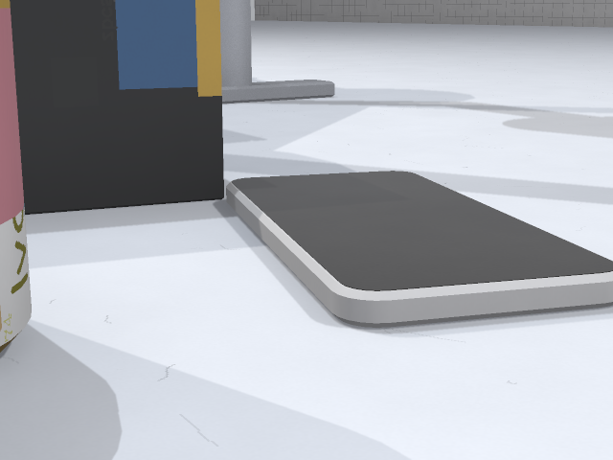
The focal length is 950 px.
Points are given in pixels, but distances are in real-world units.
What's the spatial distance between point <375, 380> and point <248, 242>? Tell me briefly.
About 110 millimetres apart.
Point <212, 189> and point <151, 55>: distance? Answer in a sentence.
They're about 51 millimetres apart.
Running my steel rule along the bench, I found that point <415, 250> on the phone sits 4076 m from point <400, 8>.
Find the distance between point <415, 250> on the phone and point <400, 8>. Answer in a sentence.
4076 m can't be right. It looks like about 4076 millimetres.
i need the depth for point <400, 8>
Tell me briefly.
About 4175 millimetres from the camera.
